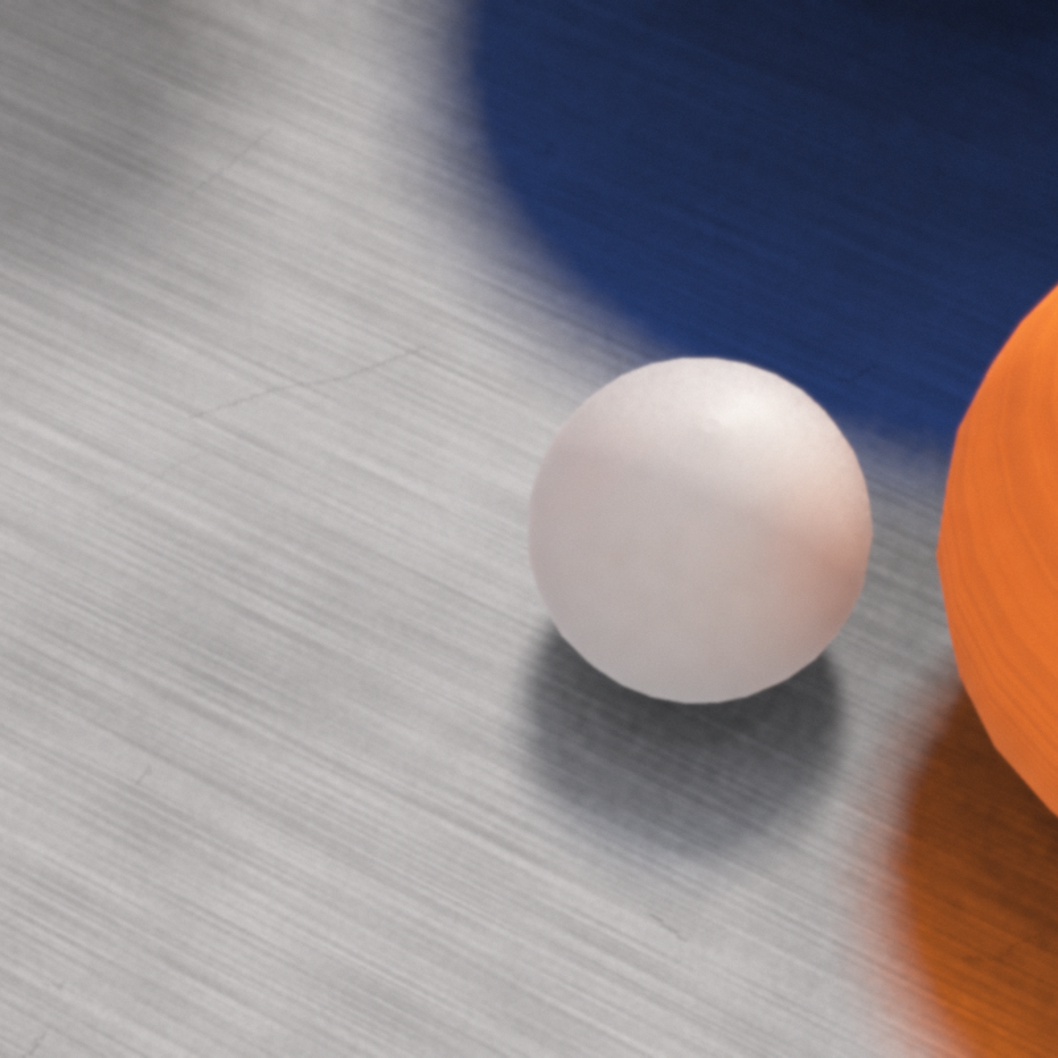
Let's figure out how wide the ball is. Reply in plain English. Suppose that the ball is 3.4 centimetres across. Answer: The true width of the ball is 3.4 centimetres.
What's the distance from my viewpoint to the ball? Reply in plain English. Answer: The ball is at a depth of 32.7 centimetres.
